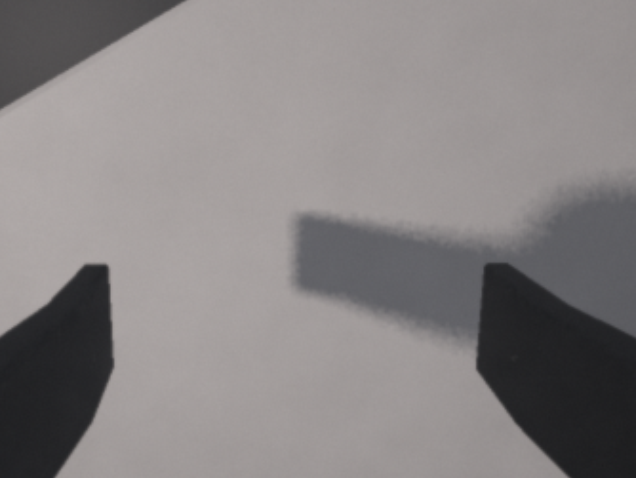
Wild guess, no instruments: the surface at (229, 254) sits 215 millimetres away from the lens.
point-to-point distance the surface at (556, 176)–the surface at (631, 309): 45 millimetres
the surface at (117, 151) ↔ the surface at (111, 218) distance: 19 millimetres
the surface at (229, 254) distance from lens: 182 millimetres
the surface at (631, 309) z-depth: 200 millimetres
